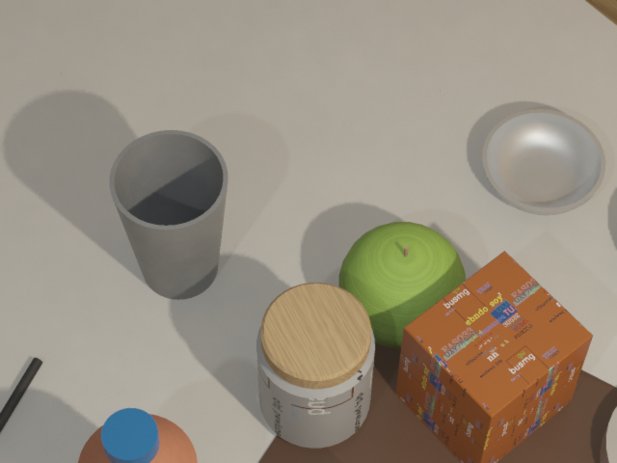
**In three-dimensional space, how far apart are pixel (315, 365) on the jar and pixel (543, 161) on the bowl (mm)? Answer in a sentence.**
It comes to 278 mm.

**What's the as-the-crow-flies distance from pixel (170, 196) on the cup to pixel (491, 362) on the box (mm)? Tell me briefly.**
Around 250 mm.

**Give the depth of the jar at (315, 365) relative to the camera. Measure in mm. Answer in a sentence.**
It's 925 mm away.

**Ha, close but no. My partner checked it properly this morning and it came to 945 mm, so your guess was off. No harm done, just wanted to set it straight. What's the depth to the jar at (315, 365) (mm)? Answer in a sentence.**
That's 945 mm.

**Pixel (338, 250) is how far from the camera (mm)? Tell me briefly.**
Depth: 1104 mm.

